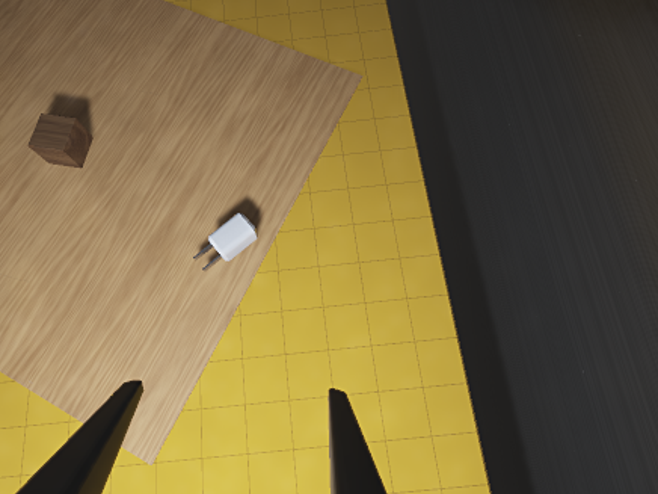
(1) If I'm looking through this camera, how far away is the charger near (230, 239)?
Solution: Approximately 341 millimetres
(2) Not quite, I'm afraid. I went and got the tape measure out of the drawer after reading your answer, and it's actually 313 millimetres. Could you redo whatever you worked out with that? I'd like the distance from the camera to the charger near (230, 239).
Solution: 313 millimetres
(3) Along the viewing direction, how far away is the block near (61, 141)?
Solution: Approximately 323 millimetres
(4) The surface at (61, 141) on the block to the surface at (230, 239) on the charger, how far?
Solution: Approximately 161 millimetres
